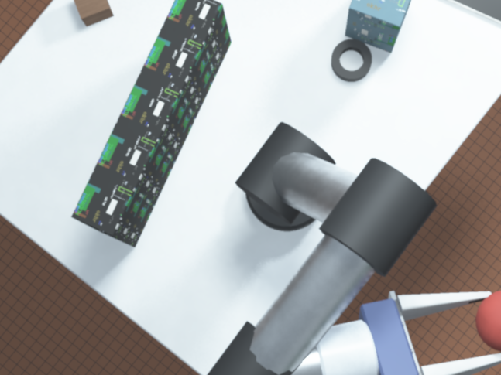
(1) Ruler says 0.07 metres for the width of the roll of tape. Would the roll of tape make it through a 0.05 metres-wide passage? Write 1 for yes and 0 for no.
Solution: 0
